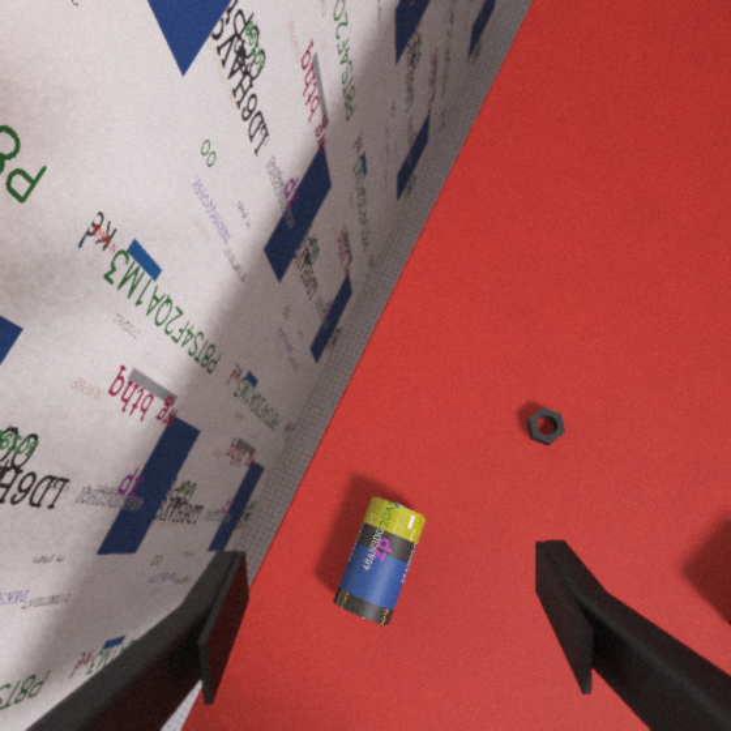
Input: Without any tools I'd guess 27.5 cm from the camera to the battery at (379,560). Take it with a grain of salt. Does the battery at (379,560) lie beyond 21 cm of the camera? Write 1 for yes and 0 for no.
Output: 1
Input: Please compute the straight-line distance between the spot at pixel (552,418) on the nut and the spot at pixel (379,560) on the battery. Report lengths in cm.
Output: 13.4
